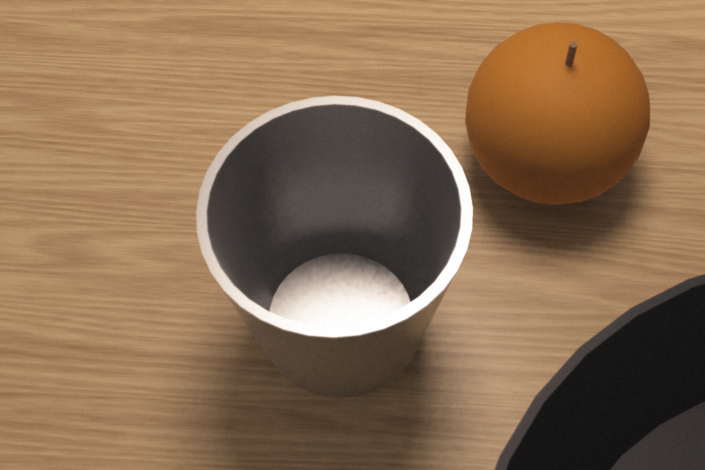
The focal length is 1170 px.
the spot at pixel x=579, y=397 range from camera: 35 cm
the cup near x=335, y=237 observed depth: 40.2 cm
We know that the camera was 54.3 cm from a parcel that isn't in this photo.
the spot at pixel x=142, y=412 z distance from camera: 38.8 cm
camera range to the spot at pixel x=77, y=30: 46.4 cm
